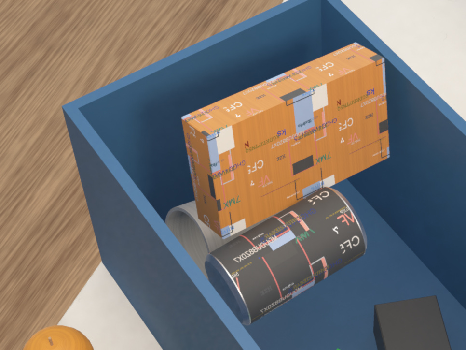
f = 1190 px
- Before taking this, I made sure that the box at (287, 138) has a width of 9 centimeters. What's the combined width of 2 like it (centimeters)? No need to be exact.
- 18 centimeters
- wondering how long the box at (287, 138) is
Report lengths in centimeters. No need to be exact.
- 16 centimeters
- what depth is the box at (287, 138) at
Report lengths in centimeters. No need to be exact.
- 83 centimeters
